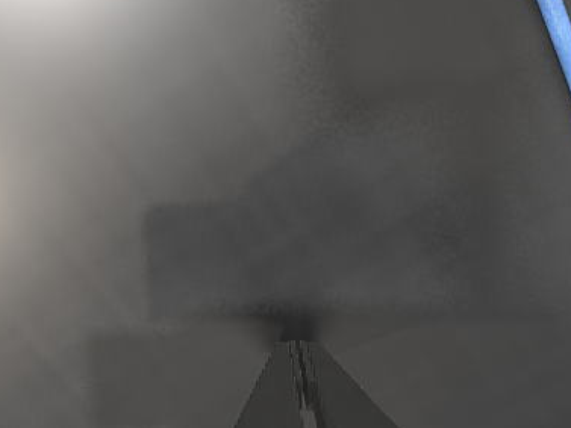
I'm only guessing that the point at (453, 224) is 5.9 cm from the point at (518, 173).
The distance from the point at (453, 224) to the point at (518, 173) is 1.6 cm.
